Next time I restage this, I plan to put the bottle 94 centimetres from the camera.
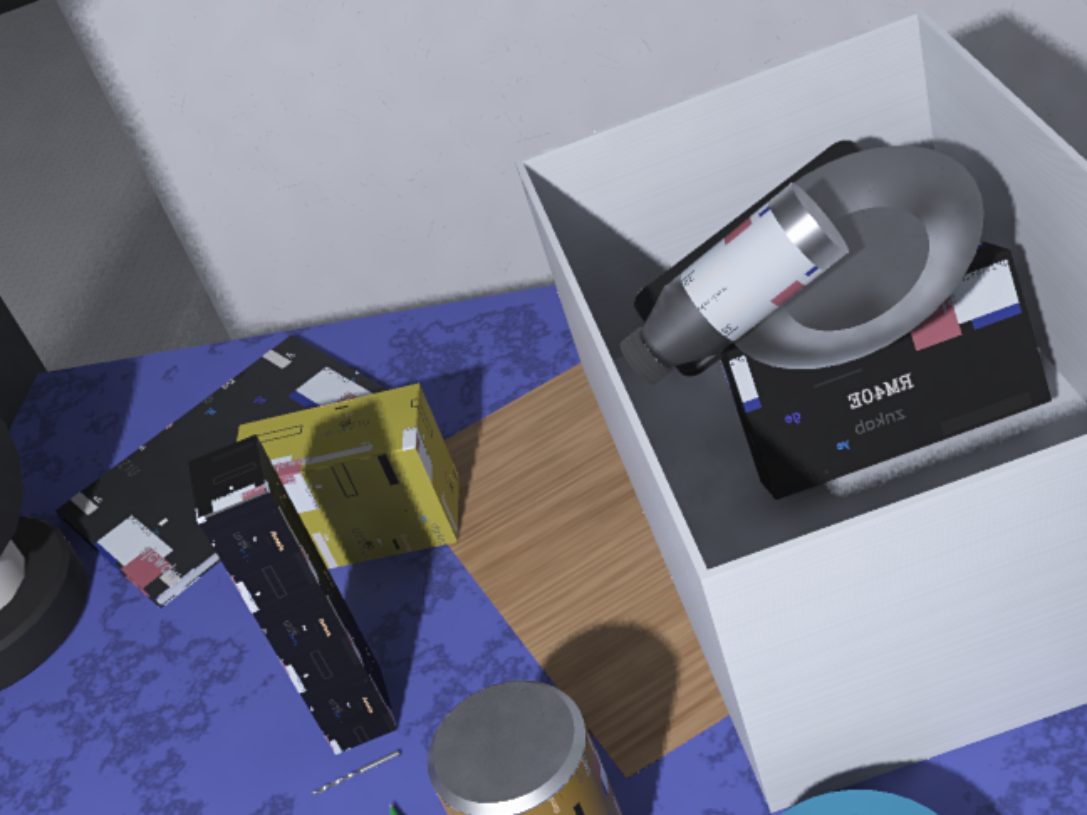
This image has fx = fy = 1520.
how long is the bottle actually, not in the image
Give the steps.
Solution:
Depth ≈ 80.2 cm
Endpoints: (633, 368), (824, 213)
Size in the image = √((824 - 633)² + (368 - 213)²) = 246 px
True size = depth × size in the image / focal length = 80.2 × 246 / 1520 = 13.0 cm
